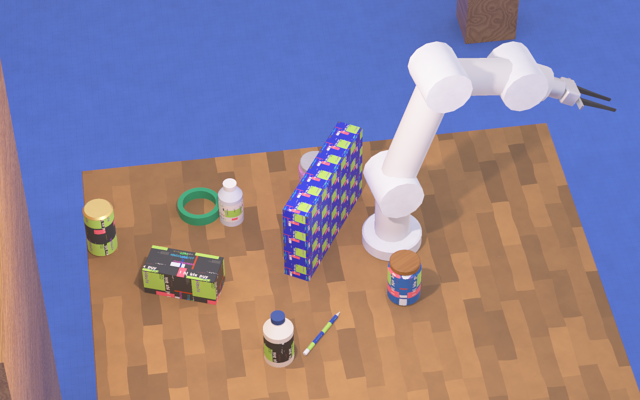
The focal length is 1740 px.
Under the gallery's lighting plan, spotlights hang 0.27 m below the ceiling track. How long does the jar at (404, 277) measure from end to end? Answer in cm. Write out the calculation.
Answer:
Depth ≈ 370.9 cm
Endpoints: (403, 305), (405, 249)
Apparent size = √((405 - 403)² + (305 - 249)²) = 56 px
True size = depth · apparent size / focal length = 370.9 · 56 / 1740 = 11.9 cm
